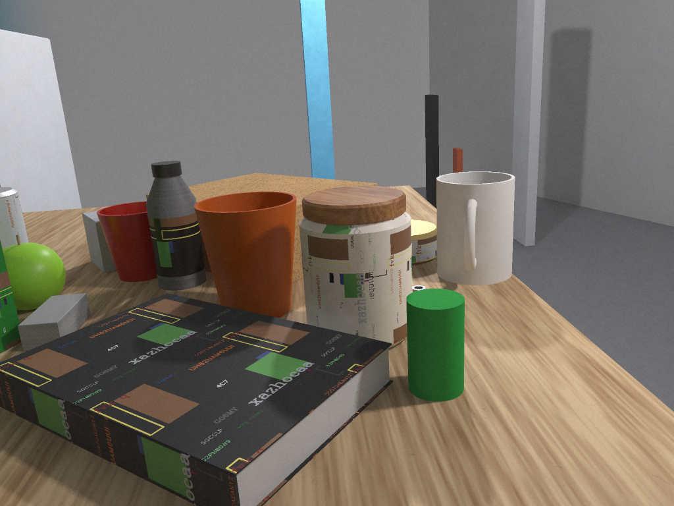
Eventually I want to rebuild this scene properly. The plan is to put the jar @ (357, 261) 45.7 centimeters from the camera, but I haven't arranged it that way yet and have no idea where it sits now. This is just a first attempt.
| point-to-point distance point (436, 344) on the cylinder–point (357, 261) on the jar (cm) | 8.9 |
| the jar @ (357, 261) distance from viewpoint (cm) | 41.5 |
